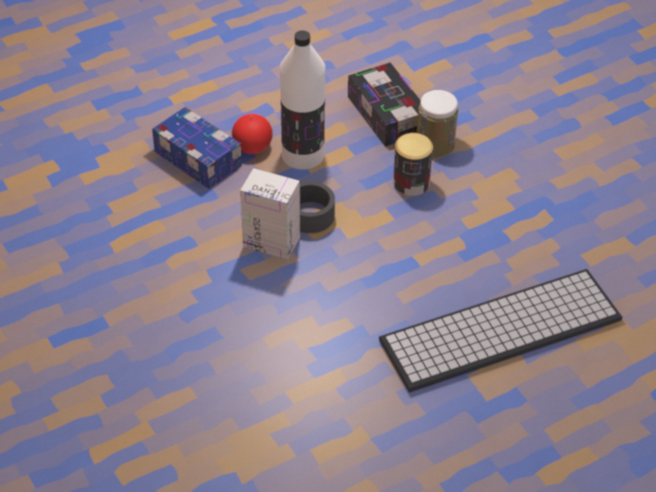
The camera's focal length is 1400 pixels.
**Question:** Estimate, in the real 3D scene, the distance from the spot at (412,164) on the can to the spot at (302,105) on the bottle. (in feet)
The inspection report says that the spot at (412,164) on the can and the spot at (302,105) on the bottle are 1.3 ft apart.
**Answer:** 1.3

